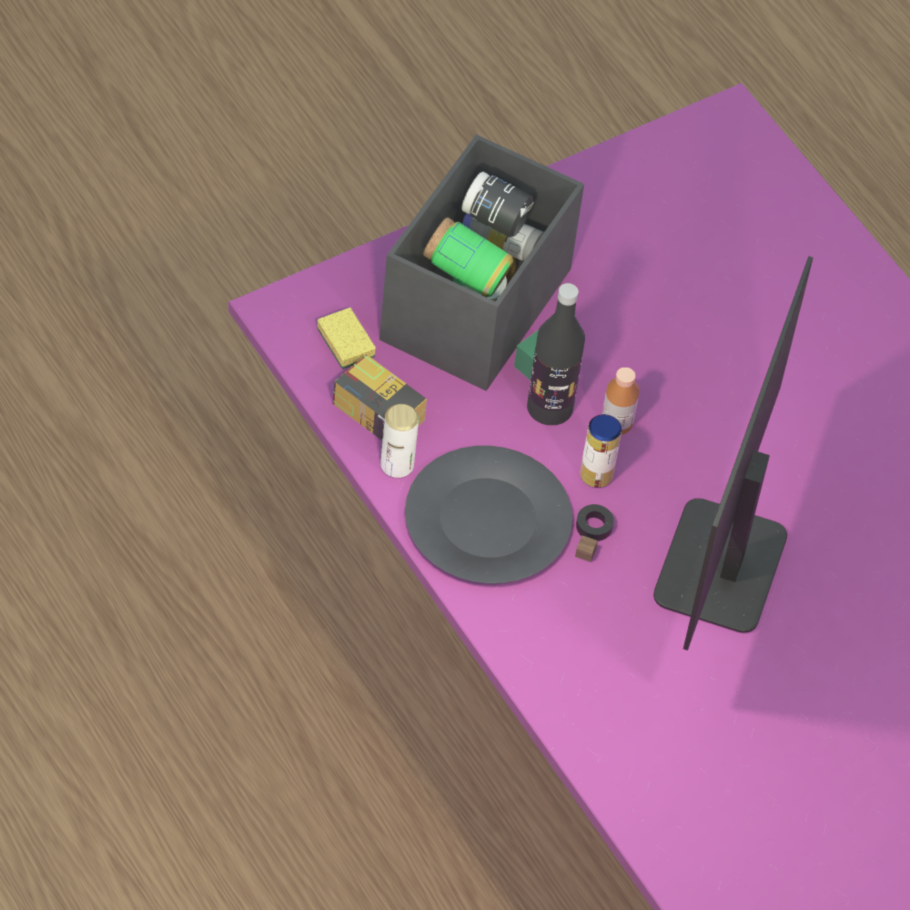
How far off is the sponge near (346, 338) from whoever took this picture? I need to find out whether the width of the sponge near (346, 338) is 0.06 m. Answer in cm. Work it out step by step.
Physical span ≈ 6.5 cm
Edge pixels: (330, 348), (362, 327)
Span in pixels = √((362 - 330)² + (348 - 327)²) = 38 px
Focal length ≈ 3300 px
Distance = focal length · physical span / span in pixels = 3300 · 6.5 / 38 = 564.5 cm
